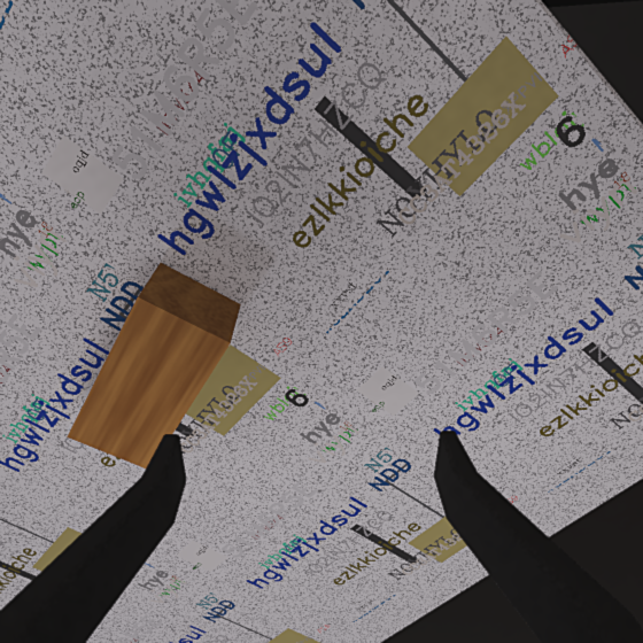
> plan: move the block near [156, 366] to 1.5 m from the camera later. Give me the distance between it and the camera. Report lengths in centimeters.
26.4 cm
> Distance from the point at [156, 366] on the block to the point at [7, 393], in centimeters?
12.9 cm
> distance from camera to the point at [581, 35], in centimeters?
92.8 cm
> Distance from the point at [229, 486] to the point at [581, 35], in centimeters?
100.1 cm
